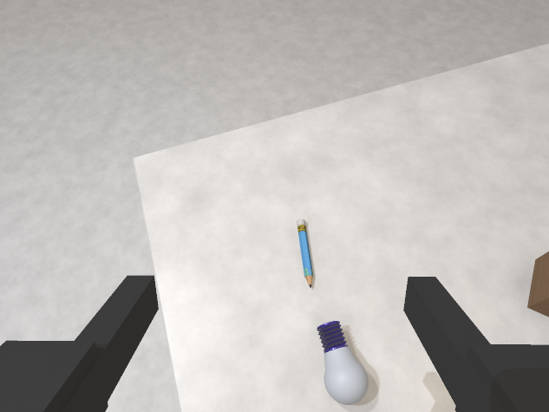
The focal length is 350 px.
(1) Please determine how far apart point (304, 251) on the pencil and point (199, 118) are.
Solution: About 124.1 cm.
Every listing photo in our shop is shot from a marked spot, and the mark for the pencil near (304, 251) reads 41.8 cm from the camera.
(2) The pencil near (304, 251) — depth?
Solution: 41.8 cm.
